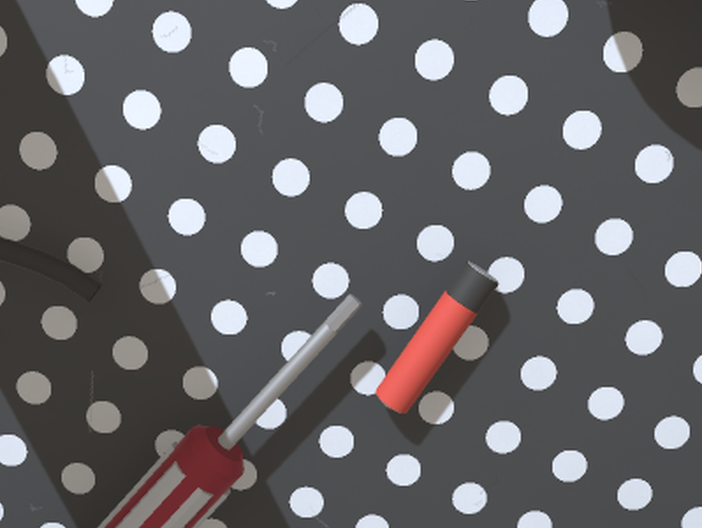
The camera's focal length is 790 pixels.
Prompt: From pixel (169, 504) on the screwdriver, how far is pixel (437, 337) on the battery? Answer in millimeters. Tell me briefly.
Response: Around 84 millimeters.

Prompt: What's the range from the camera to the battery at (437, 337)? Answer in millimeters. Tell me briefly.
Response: Somewhere near 207 millimeters.

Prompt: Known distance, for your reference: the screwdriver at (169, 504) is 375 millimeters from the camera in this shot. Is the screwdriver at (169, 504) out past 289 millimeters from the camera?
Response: yes

